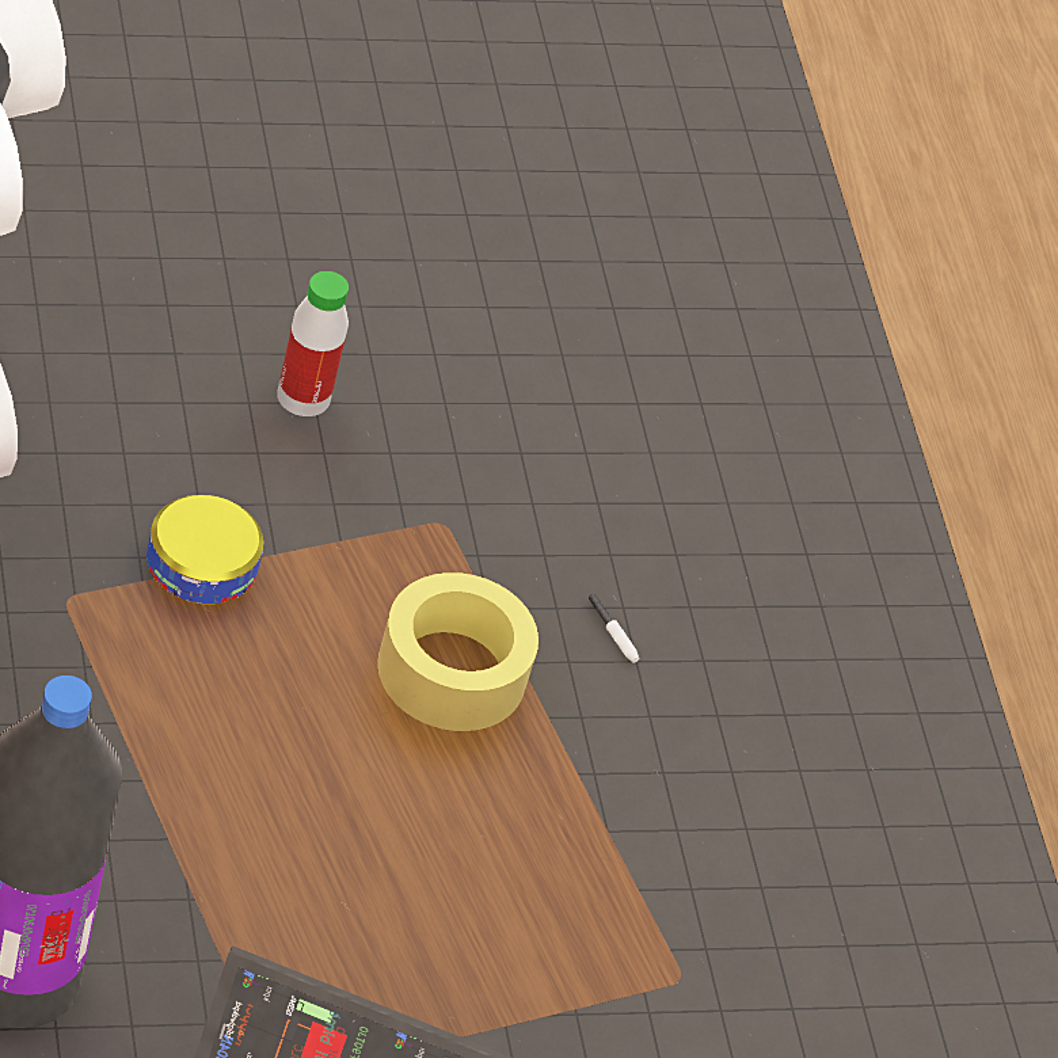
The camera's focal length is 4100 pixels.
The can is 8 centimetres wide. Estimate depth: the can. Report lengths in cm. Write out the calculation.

True span = 8.0 cm (given)
Edges: (150, 538), (259, 560)
Span in the image = sqrt((259 - 150)**2 + (560 - 538)**2) = 111 px
Distance = focal length * true span / span in the image = 4100 * 8.0 / 111 = 295.5 cm
